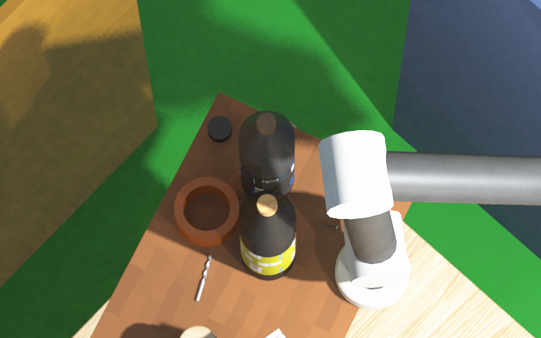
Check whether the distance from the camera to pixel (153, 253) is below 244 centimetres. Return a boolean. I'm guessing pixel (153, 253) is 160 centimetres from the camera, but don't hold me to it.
false
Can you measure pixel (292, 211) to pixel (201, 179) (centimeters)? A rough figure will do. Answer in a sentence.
Taking depth into account, pixel (292, 211) and pixel (201, 179) are 26 centimetres apart.
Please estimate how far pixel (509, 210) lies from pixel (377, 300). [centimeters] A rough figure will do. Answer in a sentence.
Going straight from pixel (509, 210) to pixel (377, 300) covers 91 centimetres.
